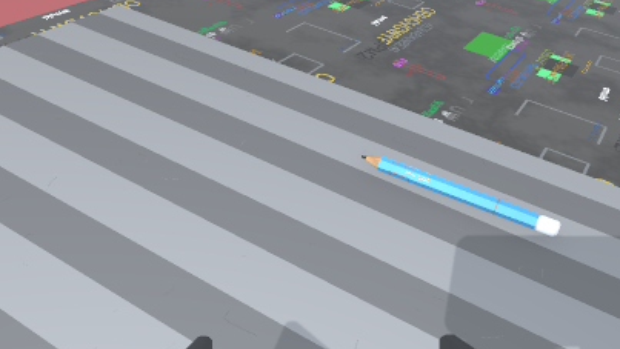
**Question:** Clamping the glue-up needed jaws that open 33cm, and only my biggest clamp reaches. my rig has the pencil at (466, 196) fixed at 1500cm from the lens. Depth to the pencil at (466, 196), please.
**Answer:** 1500cm can't be right. It looks like about 29.3cm.

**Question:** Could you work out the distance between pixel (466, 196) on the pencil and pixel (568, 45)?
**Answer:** 26.6cm

